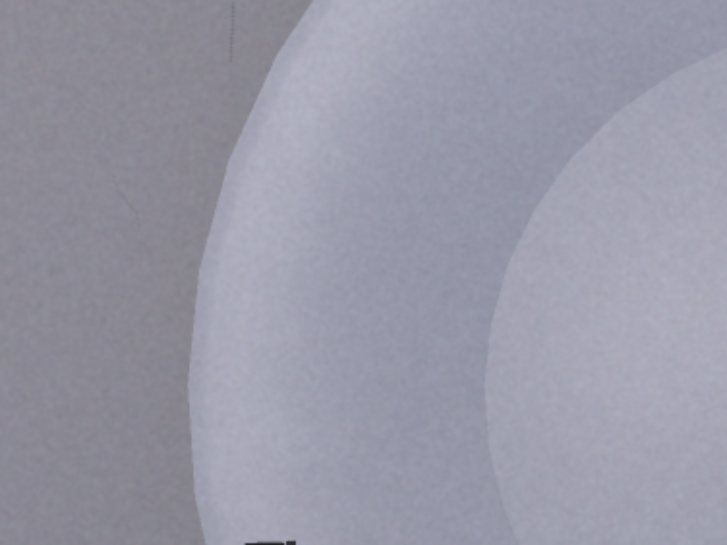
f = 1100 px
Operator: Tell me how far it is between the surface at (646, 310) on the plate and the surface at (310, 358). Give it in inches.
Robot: Somewhere around 2 inches.
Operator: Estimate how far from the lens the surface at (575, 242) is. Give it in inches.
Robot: About 6 inches from the camera.
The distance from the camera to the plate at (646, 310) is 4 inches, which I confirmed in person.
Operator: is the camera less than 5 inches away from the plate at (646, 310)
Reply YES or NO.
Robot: YES
